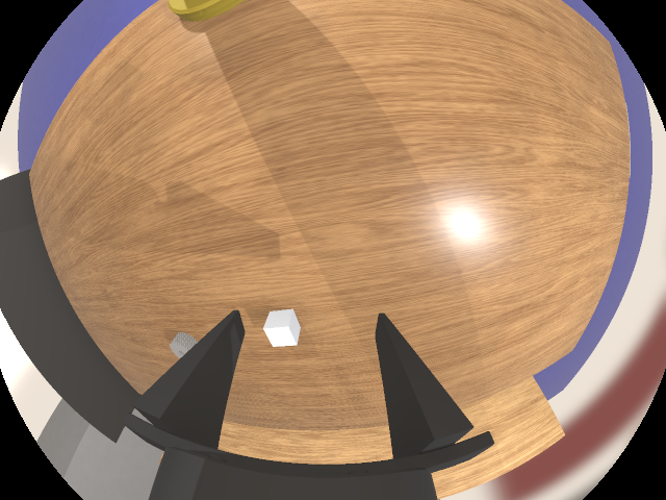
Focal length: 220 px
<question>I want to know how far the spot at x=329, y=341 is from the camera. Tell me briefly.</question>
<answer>20.7 cm, roughly.</answer>
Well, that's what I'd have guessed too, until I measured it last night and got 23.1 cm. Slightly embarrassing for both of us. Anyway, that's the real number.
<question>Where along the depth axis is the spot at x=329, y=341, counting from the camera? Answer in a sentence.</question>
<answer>The depth is 23.1 cm.</answer>
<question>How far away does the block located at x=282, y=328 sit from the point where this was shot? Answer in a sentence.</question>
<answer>It's 19.1 cm away.</answer>
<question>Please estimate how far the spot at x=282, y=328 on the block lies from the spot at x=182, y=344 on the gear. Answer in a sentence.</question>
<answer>It comes to 16.4 cm.</answer>
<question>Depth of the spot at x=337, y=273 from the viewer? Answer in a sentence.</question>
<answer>The camera is 19.5 cm from the spot at x=337, y=273.</answer>
